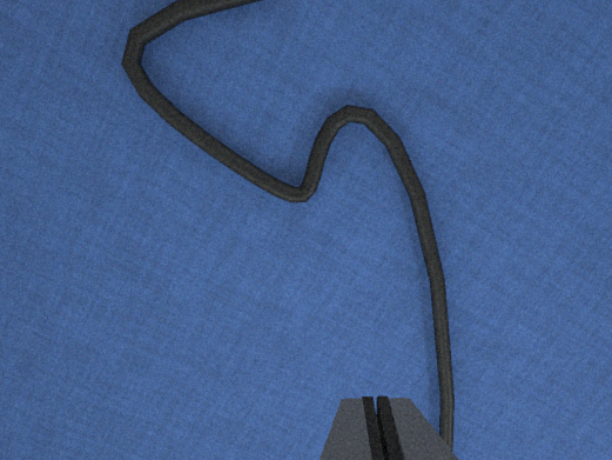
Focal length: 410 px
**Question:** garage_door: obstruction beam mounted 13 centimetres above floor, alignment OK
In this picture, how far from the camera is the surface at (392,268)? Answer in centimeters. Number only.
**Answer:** 15

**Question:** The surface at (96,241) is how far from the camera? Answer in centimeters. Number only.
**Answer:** 15.1

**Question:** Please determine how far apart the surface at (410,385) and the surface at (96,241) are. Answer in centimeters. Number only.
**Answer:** 13

